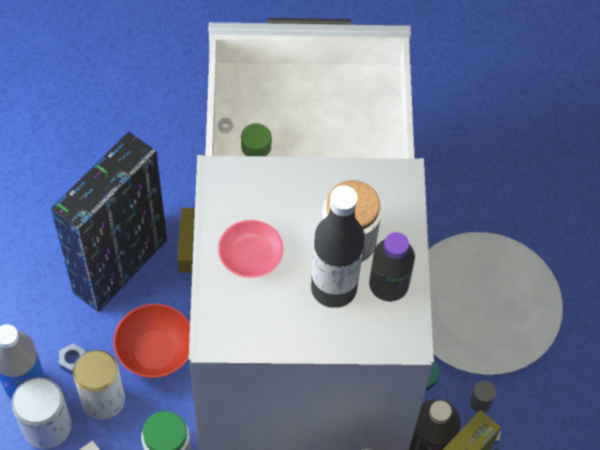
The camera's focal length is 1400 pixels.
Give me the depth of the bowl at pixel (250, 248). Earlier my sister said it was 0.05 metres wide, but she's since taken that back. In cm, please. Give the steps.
Real size ≈ 8.1 cm
Opposite edges: (228, 270), (272, 227)
Apparent size = sqrt((272 - 228)^2 + (270 - 227)^2) = 62 px
Distance = focal length * real size / apparent size = 1400 * 8.1 / 62 = 182.9 cm
